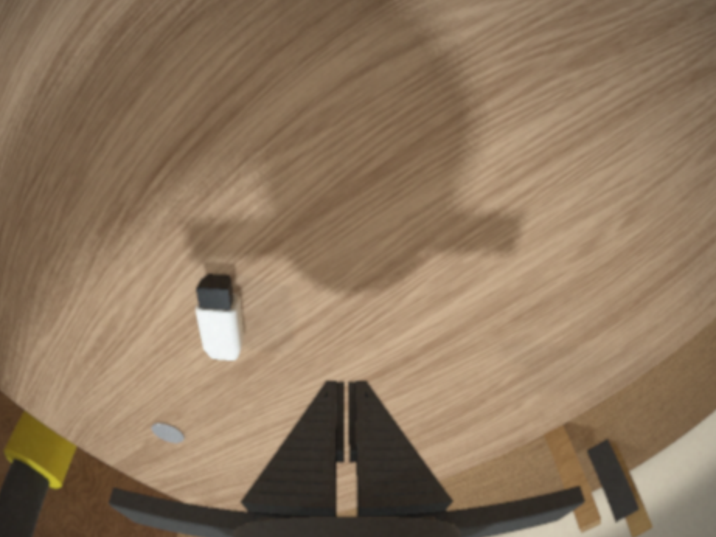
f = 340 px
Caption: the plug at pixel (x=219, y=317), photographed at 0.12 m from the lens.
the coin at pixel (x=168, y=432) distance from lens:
0.178 m
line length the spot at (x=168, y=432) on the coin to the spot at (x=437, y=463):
0.189 m
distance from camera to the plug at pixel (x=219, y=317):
0.12 m
